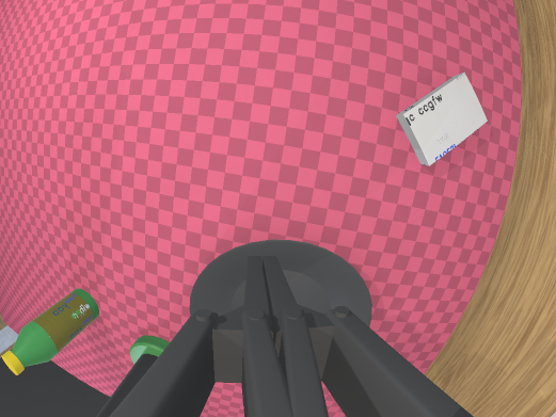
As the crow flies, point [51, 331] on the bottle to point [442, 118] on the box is 47.8 centimetres.
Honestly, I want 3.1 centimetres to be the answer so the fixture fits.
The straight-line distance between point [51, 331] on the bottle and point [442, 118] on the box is 47.8 centimetres.
